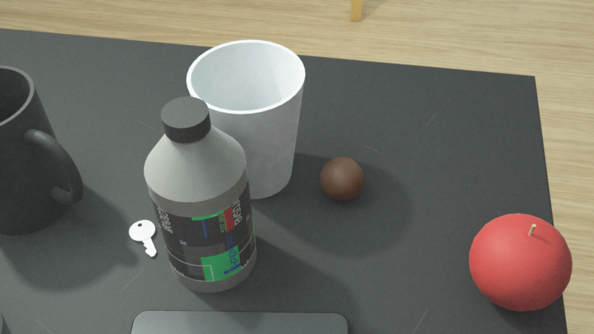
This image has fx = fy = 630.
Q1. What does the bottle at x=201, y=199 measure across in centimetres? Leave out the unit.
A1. 6.6

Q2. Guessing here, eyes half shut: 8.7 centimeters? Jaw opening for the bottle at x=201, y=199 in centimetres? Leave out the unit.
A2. 6.6

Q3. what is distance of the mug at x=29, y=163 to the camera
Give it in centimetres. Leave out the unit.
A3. 48.2

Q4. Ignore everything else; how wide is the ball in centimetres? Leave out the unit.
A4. 3.6

